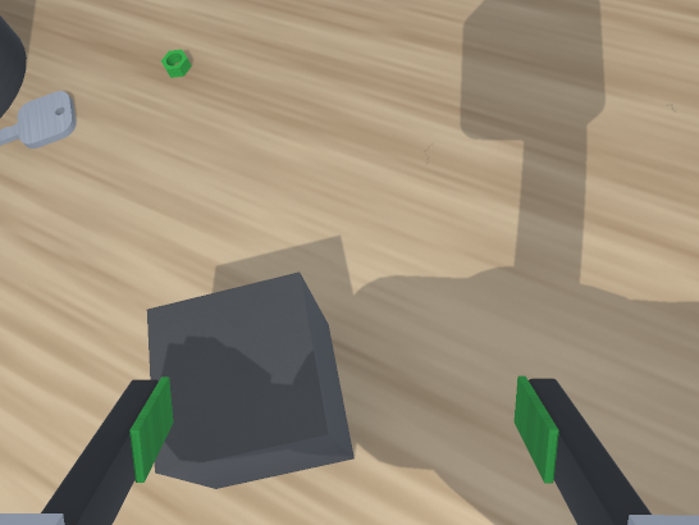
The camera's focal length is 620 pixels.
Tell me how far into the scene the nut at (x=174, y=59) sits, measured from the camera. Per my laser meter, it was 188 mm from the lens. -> 188 mm
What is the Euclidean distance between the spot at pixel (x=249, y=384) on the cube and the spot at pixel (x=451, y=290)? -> 56 mm
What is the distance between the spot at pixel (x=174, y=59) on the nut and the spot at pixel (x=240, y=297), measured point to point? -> 104 mm
